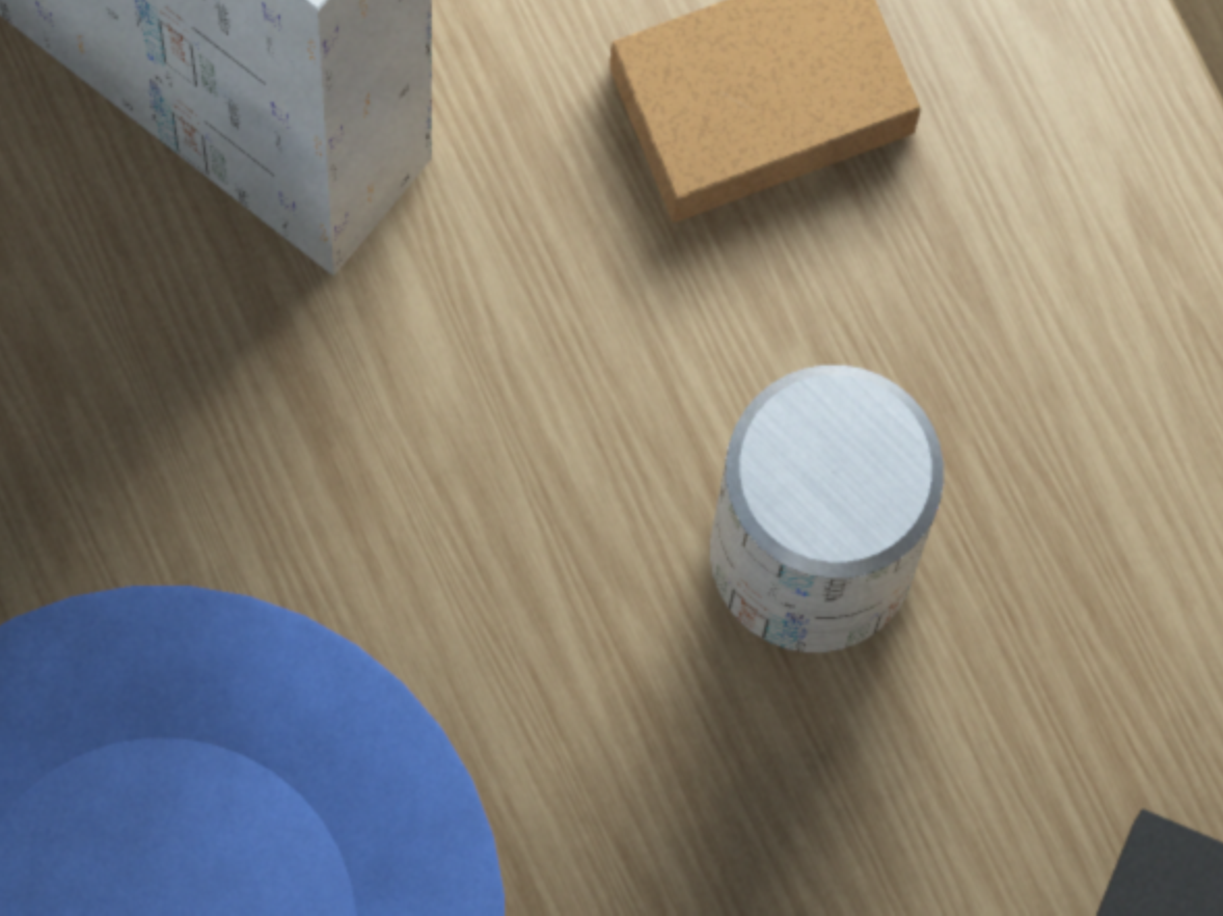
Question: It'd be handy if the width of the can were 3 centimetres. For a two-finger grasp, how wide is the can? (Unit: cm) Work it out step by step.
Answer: Distance from the camera ≈ 188.9 cm
Opposite edges: (723, 474), (925, 542)
Apparent span = √((925 − 723)² + (542 − 474)²) = 213 px
Focal length ≈ 6260 px
Real span = distance from the camera × apparent span ÷ focal length = 188.9 × 213 ÷ 6260 = 6.4 cm
